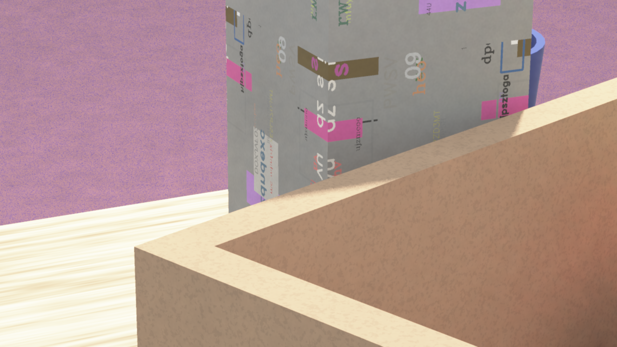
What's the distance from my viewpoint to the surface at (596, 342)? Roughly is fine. 0.5 meters
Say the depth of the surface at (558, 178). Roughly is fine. 0.47 meters
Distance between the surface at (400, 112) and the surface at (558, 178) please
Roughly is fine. 0.05 meters
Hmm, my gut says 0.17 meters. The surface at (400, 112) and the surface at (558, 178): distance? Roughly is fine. 0.05 meters
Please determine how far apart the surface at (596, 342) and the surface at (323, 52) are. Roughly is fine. 0.13 meters
